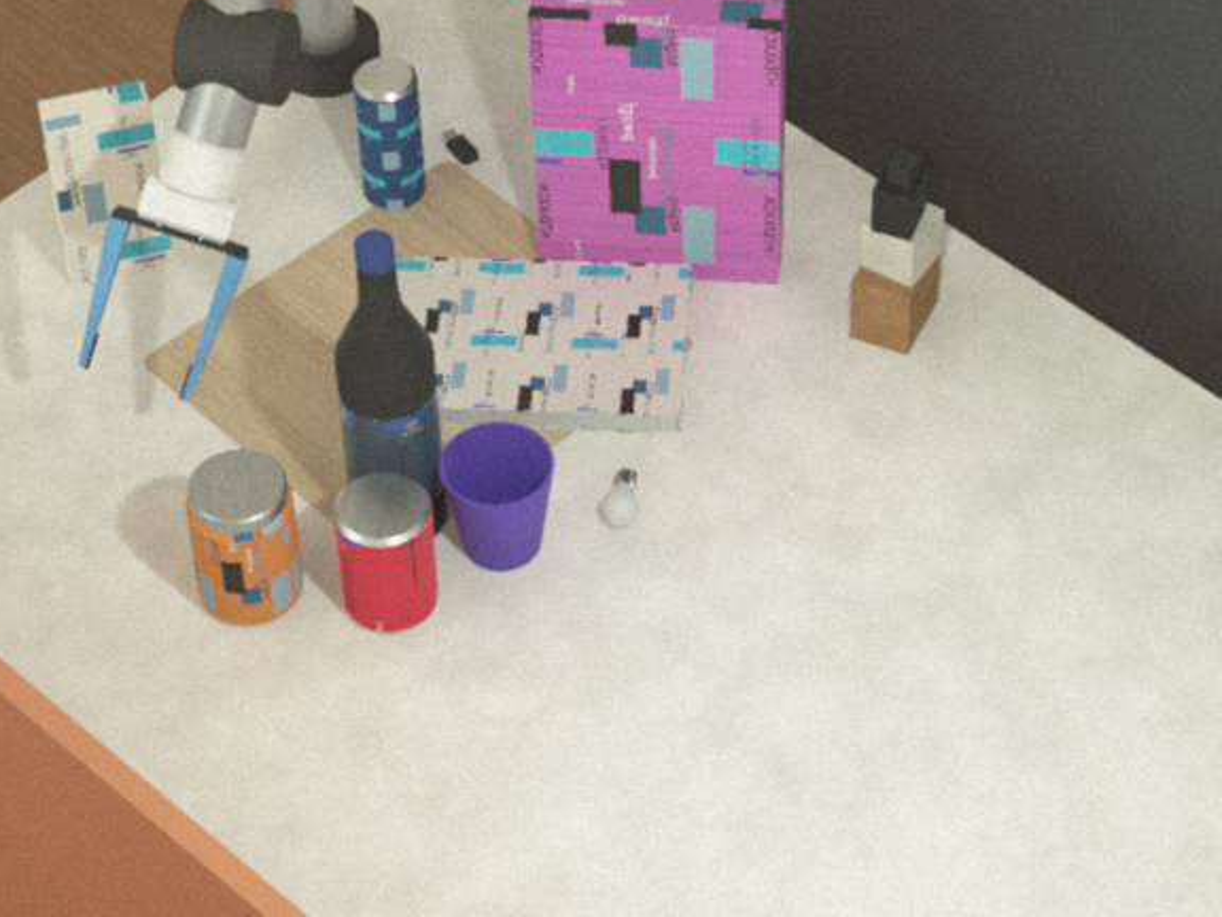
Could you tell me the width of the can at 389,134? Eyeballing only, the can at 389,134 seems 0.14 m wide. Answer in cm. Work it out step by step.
Distance from the camera: about 339.9 cm
Opposite edges: (360, 136), (421, 130)
Size in the image = sqrt((421 - 360)^2 + (136 - 130)^2) = 61 px
Focal length: about 4110 px
Actual size = distance from the camera * size in the image / focal length = 339.9 * 61 / 4110 = 5.0 cm
